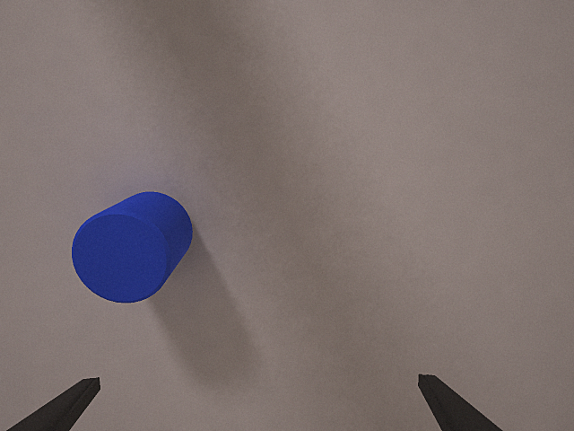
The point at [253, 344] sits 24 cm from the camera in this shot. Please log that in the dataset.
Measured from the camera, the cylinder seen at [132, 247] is 17.4 cm away.
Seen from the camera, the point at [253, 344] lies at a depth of 24 cm.
